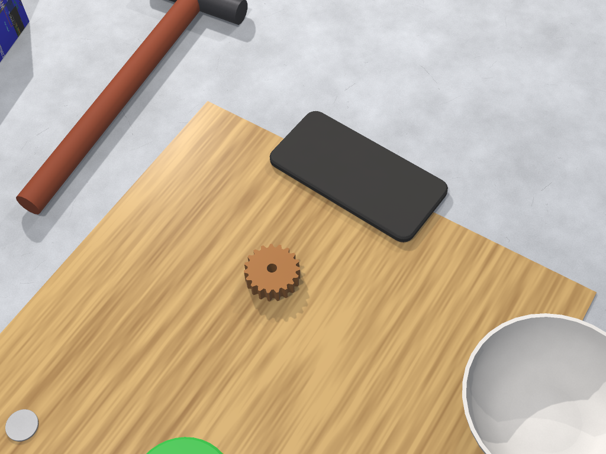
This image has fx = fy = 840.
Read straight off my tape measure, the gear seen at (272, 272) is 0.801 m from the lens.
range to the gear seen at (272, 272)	0.801 m
